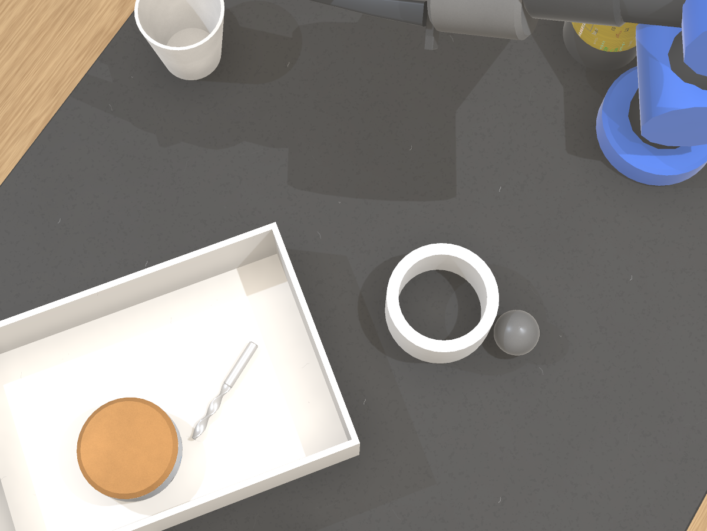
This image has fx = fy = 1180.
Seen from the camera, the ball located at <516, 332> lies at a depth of 39.9 inches.
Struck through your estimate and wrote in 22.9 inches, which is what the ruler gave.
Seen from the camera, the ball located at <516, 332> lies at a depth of 22.9 inches.
